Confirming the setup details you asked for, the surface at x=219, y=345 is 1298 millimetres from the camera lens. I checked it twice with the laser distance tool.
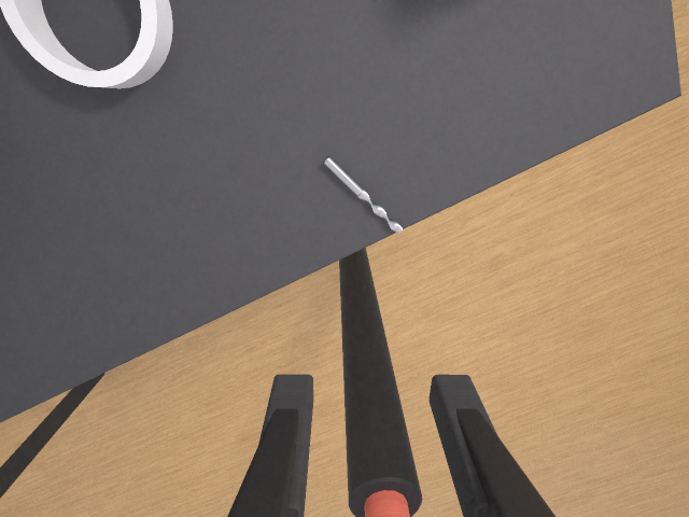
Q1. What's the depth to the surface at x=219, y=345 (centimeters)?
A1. 129.8 centimeters

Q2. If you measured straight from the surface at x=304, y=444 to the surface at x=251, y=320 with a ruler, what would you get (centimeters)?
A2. 124.7 centimeters

